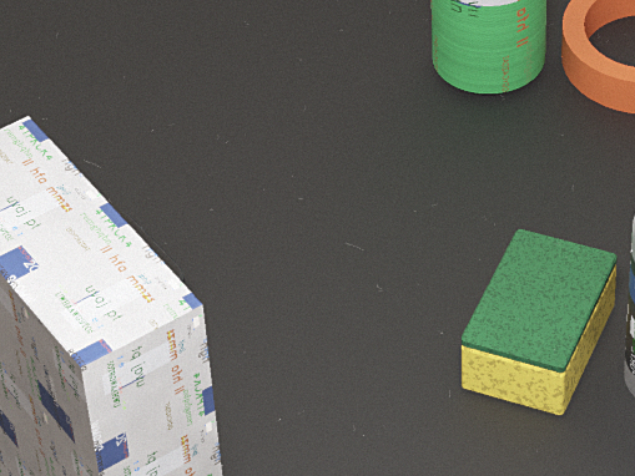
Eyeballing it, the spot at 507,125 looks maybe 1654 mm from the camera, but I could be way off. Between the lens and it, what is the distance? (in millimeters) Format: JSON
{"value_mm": 1467}
